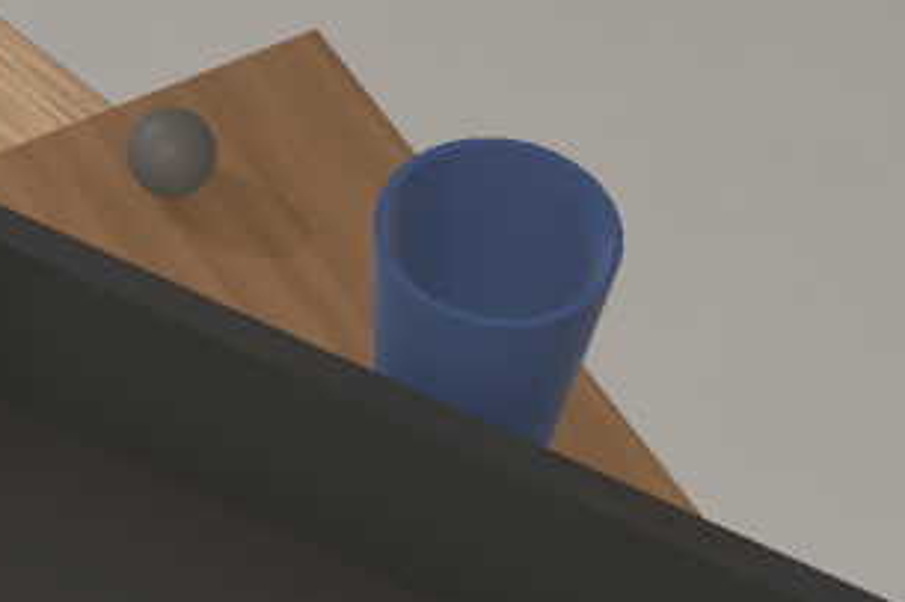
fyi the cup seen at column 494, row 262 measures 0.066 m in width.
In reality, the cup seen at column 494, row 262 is 0.066 m wide.
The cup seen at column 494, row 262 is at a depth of 1.083 m.
